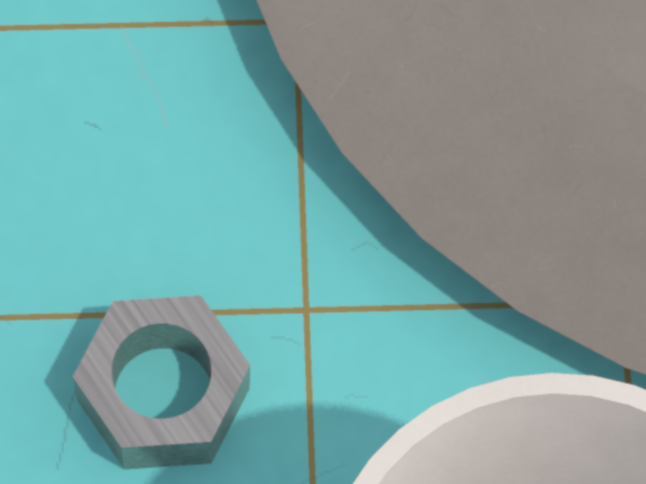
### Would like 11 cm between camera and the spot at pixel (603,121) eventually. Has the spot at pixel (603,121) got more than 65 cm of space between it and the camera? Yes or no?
no

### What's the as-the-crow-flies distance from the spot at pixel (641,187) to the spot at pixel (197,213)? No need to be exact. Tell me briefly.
Going straight from the spot at pixel (641,187) to the spot at pixel (197,213) covers 8 cm.

